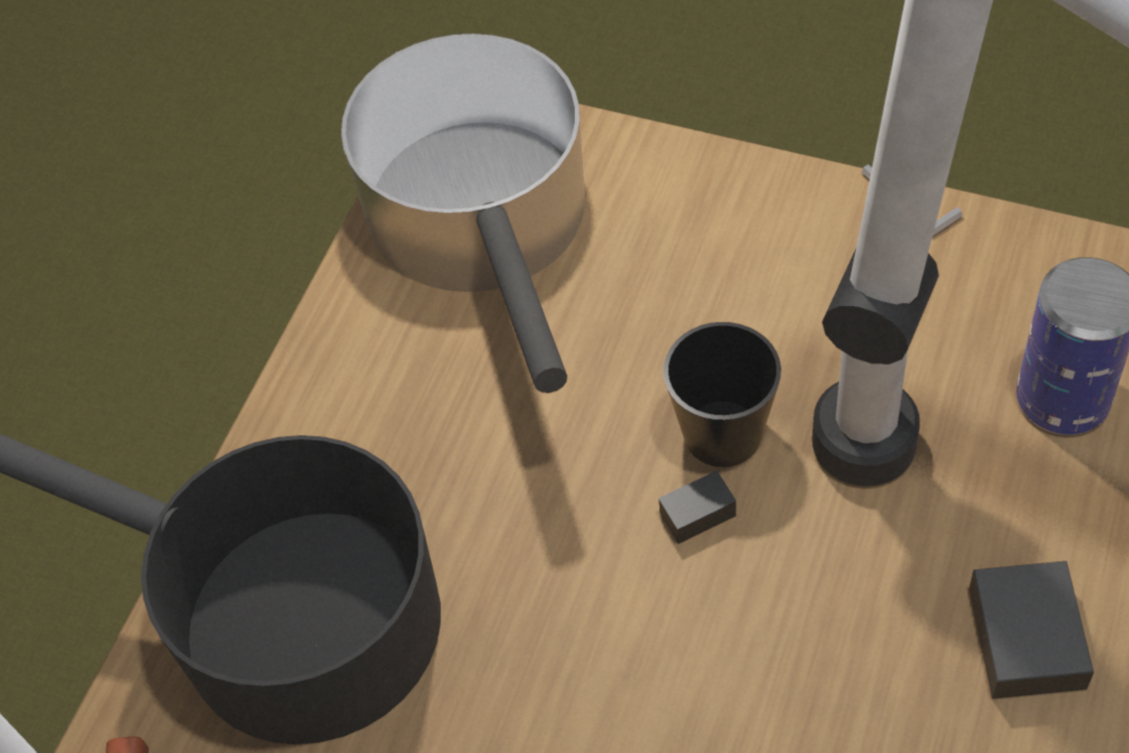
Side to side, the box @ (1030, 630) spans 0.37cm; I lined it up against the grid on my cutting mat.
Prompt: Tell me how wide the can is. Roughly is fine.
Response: 6cm

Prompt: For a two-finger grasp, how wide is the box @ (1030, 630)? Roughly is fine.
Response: That 0.37cm doesn't fit this picture. I'd estimate 6cm.

